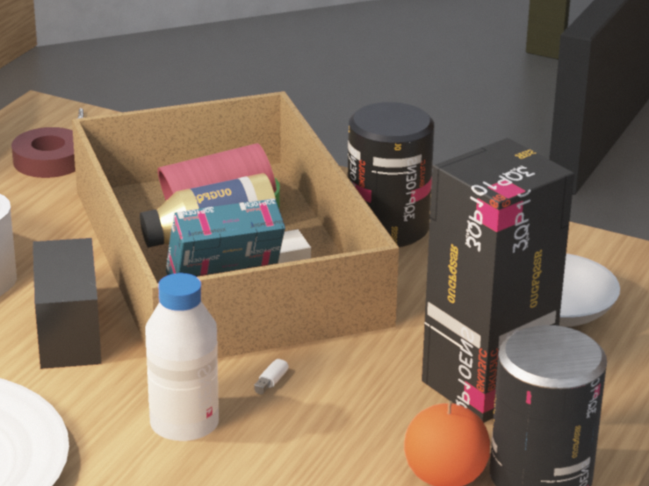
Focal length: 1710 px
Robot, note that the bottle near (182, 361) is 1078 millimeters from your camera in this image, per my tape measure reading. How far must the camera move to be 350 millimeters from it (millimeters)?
That comes to 728 millimeters.
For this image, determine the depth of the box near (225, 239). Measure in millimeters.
It's 1176 millimeters away.
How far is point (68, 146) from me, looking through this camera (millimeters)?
The camera is 1427 millimeters from point (68, 146).
